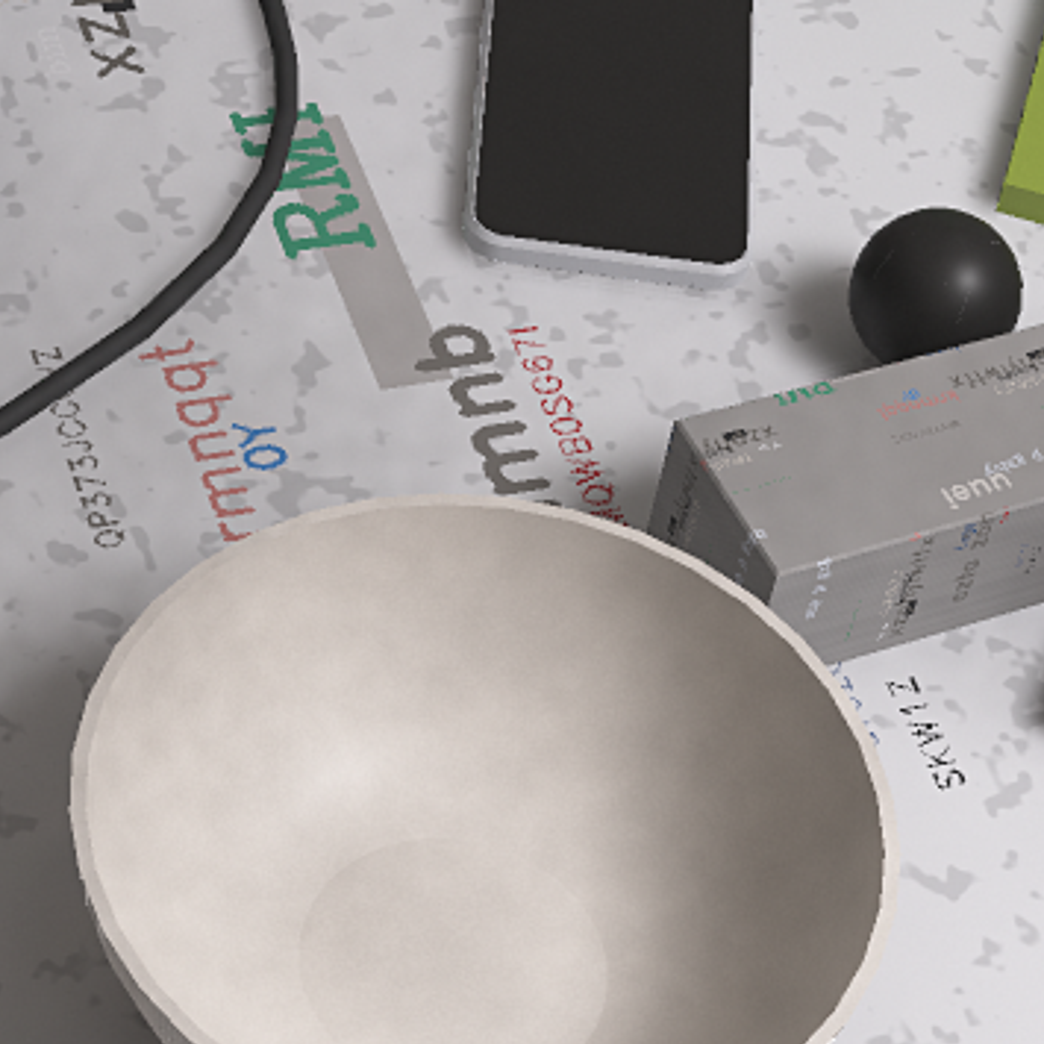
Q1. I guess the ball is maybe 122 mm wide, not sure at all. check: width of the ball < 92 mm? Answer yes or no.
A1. yes

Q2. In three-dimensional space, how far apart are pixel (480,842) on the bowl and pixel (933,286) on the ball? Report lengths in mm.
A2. 177 mm

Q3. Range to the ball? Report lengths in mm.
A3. 779 mm

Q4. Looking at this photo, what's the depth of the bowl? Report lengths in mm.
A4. 707 mm

